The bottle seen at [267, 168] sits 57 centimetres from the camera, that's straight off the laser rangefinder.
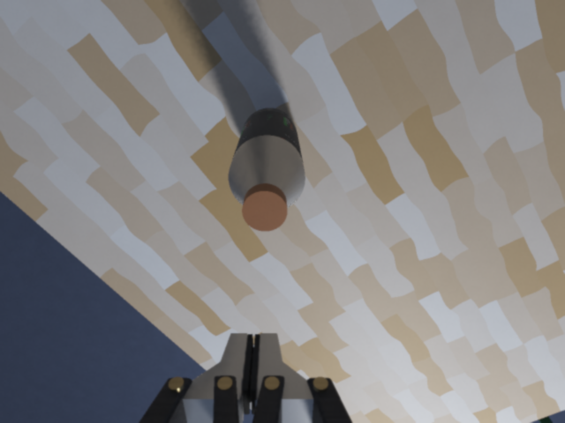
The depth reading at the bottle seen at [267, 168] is 57 centimetres.
